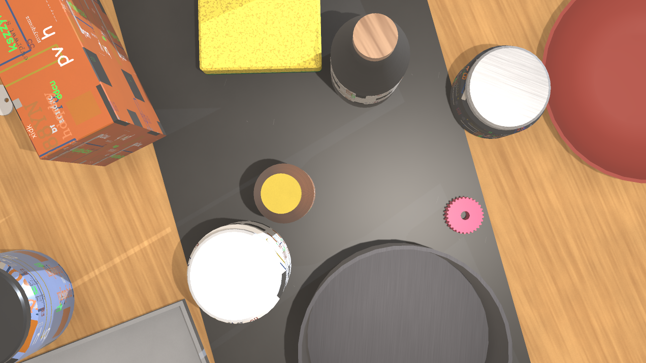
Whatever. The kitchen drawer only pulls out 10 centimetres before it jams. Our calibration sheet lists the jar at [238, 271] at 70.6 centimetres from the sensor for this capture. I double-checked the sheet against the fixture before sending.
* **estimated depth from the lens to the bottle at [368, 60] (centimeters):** 63
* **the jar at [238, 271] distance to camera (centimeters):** 70.6
